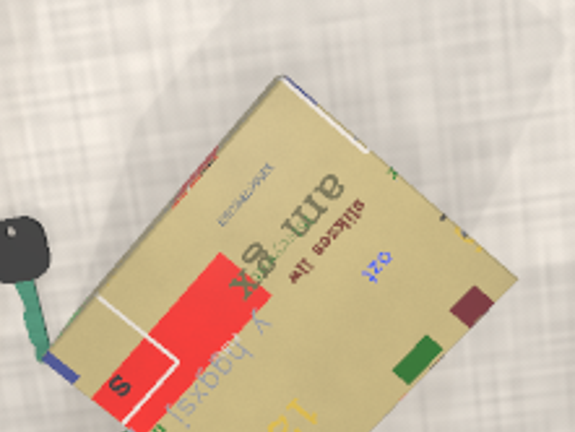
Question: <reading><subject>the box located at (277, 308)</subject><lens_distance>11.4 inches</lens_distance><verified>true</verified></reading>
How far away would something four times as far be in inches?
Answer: 45.6 inches.

